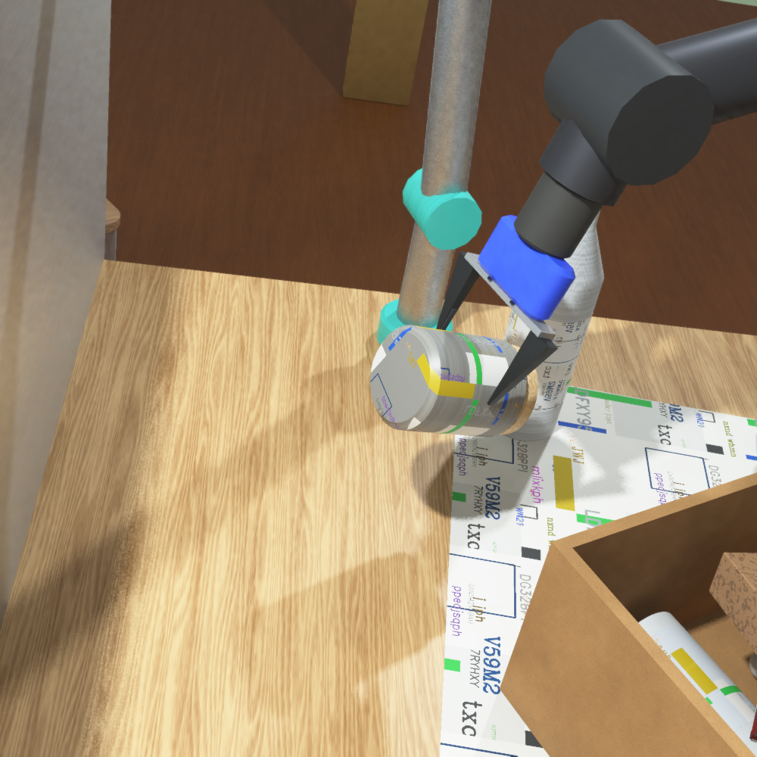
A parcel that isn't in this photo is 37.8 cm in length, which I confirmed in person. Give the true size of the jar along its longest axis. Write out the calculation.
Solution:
Depth ≈ 99.4 cm
Endpoints: (371, 372), (536, 397)
Size in pixels = √((536 − 371)² + (397 − 372)²) = 167 px
Focal length ≈ 1190 px
Physical size = depth × size in pixels / focal length = 99.4 × 167 / 1190 = 13.9 cm
